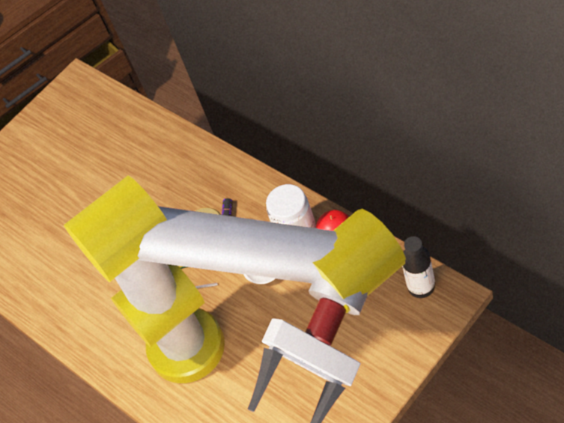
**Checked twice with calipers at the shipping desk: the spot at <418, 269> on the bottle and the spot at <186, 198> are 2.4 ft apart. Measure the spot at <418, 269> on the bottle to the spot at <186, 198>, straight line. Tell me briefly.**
The answer is 2.4 ft.

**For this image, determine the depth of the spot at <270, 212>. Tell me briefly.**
Depth: 8.5 ft.

